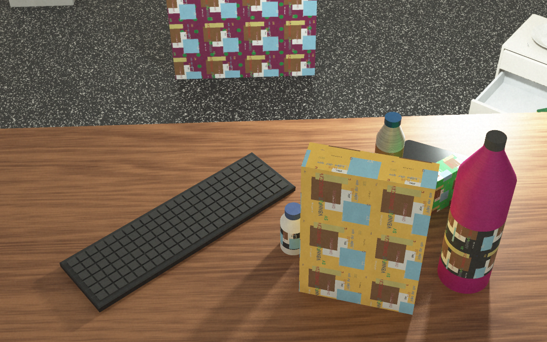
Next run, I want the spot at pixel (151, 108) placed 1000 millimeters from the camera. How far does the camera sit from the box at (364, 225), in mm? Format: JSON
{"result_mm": 1187}
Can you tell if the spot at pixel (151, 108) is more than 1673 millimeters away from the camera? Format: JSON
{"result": true}
